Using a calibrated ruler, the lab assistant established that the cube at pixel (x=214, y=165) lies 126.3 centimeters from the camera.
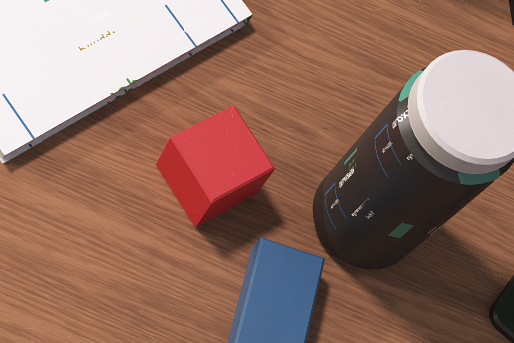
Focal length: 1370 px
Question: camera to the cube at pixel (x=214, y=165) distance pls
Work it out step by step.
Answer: Depth ≈ 126.3 cm (given)
There's nothing to calculate: the depth is 126.3 cm.
